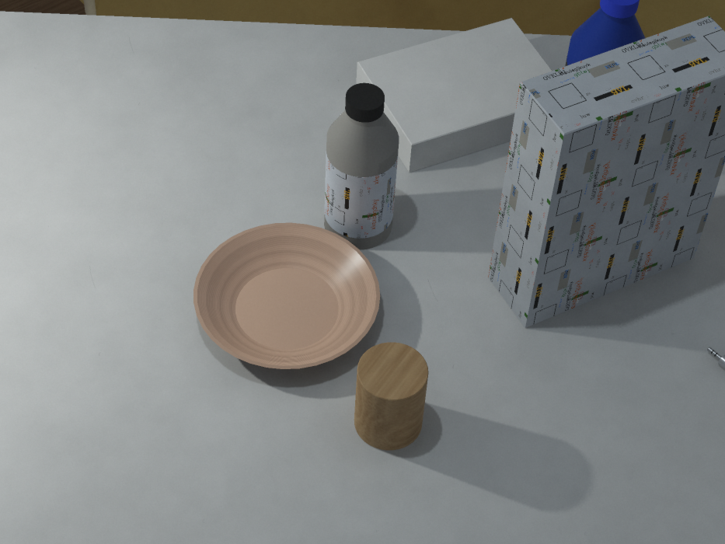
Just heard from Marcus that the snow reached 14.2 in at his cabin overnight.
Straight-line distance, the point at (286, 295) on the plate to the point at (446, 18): 53.9 in.
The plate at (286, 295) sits 48.1 in from the camera.
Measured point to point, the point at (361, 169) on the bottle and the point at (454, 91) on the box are 7.3 in apart.
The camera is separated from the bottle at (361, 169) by 46.6 in.
